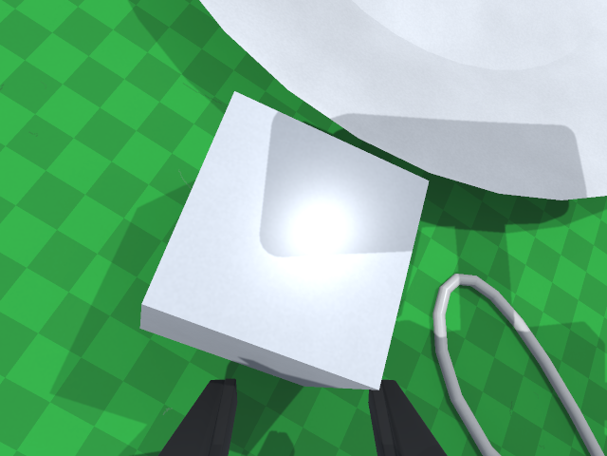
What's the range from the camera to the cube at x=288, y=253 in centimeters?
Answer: Roughly 9.2 cm.
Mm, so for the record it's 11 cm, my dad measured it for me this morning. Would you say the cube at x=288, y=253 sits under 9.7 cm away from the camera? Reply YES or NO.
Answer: NO
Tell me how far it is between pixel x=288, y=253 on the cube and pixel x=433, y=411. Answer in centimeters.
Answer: It comes to 9.2 cm.
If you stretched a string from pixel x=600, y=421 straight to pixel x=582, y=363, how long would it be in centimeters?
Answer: 2.1 cm
